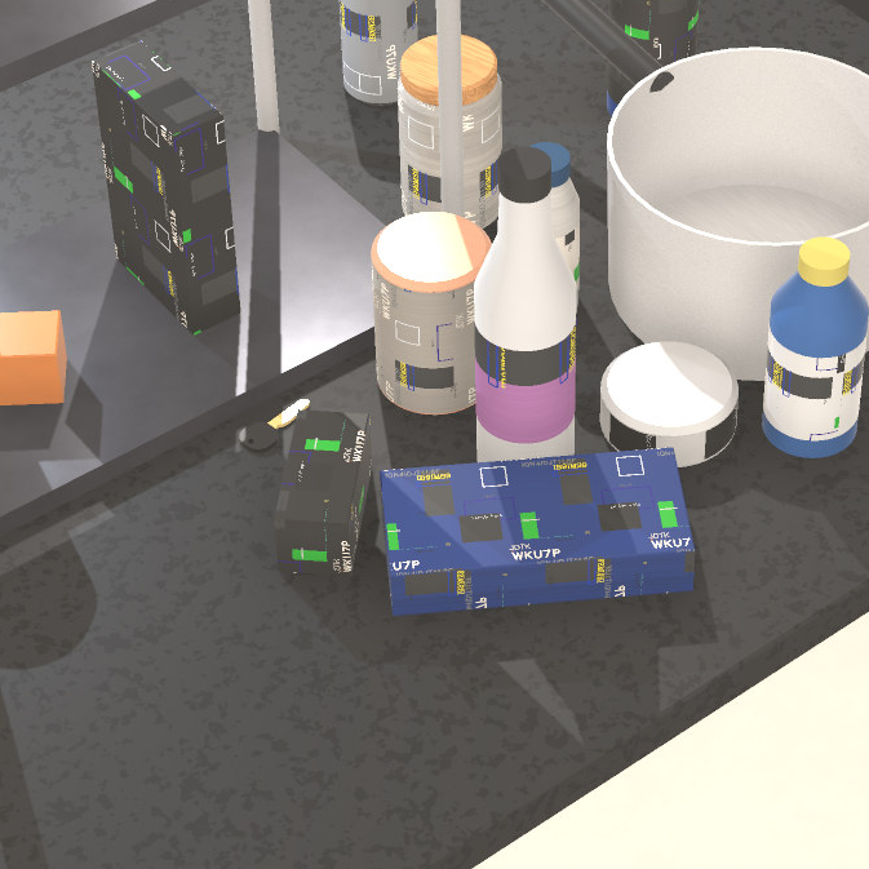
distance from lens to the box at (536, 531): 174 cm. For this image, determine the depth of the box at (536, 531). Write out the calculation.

Distance from the camera = 174.0 cm (from the question)
No estimate is needed, so the answer is 174.0 cm.
